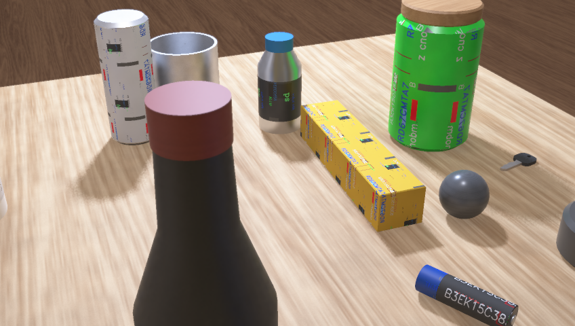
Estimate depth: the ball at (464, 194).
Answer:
The depth at the ball at (464, 194) is 53.9cm.
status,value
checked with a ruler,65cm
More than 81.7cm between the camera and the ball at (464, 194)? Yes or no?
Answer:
no
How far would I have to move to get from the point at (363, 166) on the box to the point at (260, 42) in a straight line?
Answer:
Between the point at (363, 166) on the box and the point at (260, 42), the distance is 360cm.
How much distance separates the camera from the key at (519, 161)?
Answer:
In camera coordinates, the key at (519, 161) has a depth of 78.1cm.
